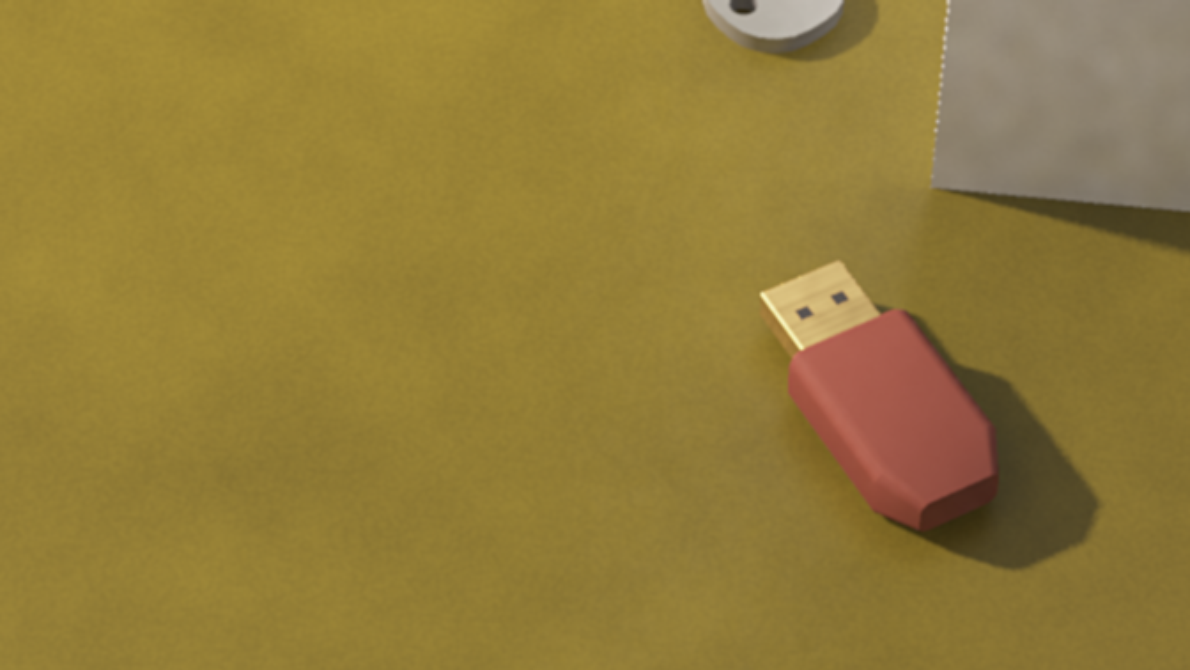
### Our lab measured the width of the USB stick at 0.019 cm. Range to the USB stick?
0.524 m

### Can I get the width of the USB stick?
That 0.019 cm doesn't fit this picture. I'd estimate 0.019 m.

